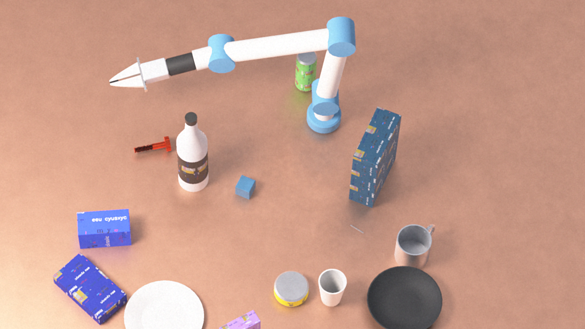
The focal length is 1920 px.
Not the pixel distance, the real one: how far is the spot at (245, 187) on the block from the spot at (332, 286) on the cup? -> 0.34 meters
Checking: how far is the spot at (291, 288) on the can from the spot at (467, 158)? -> 0.6 meters
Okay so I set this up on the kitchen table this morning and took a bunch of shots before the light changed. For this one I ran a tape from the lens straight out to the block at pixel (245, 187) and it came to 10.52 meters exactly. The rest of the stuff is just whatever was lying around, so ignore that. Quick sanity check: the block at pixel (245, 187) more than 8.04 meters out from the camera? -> yes
